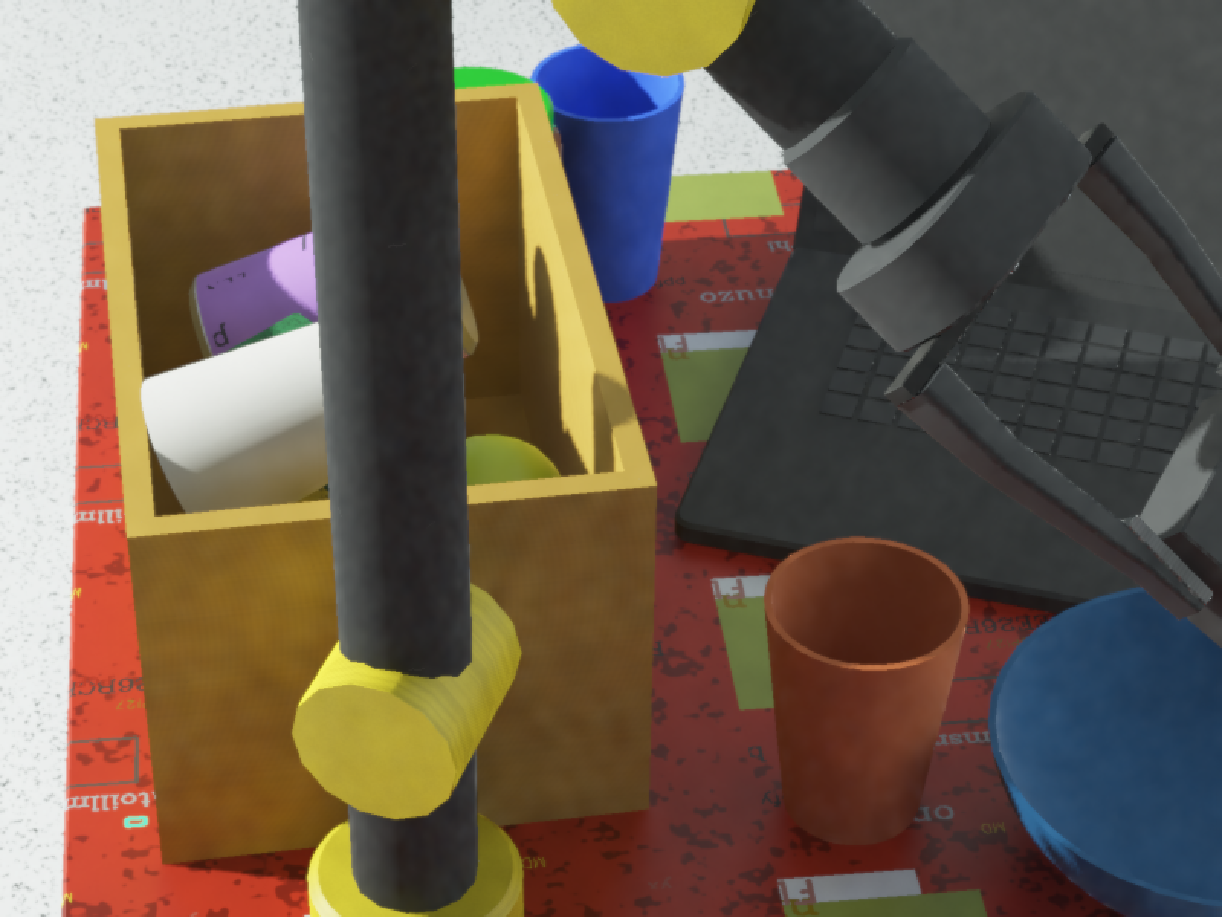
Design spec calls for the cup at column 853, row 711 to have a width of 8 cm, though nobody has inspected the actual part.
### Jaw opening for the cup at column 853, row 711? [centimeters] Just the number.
7

